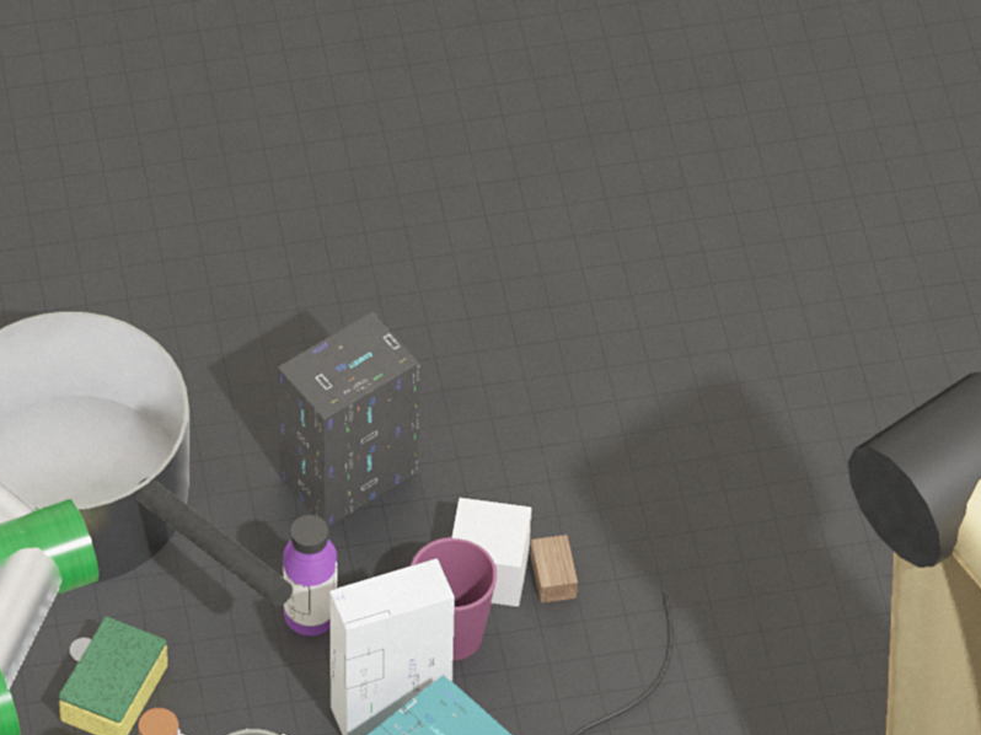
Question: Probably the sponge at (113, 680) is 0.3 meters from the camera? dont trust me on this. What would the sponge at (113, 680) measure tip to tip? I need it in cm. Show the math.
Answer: Distance from the camera ≈ 414.3 cm
Edges: (85, 729), (141, 631)
Size in the image = √((141 − 85)² + (729 − 631)²) = 113 px
Focal length ≈ 5110 px
Actual size = distance from the camera × size in the image ÷ focal length = 414.3 × 113 ÷ 5110 = 9.2 cm
